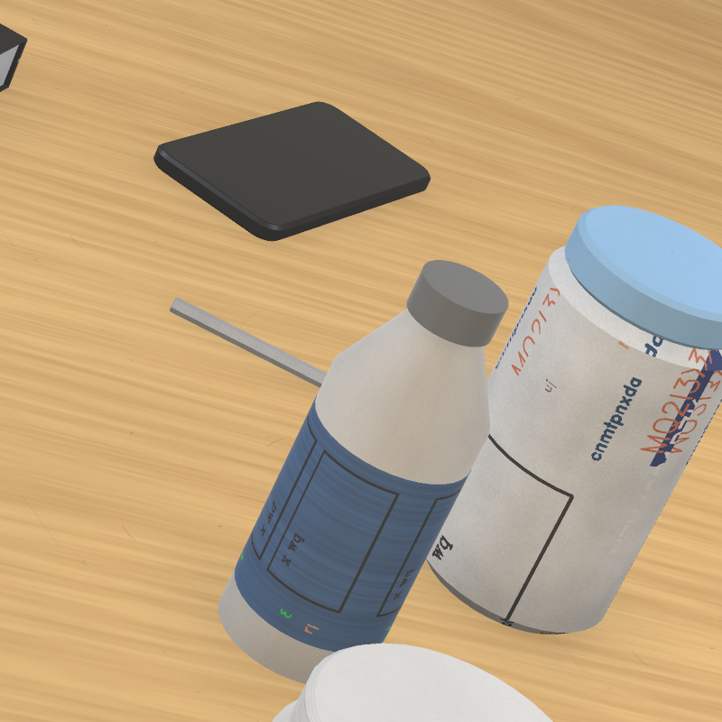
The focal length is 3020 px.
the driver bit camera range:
46.5 inches
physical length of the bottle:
5.9 inches
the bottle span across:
2.2 inches
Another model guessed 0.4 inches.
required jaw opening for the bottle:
2.2 inches
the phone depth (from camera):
52.1 inches
